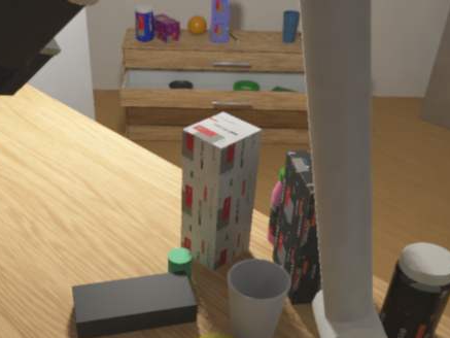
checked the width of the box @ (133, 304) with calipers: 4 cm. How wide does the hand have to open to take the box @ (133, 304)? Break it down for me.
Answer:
True span ≈ 4.0 cm (from the question)
No estimate is needed, so the answer is 4.0 cm.
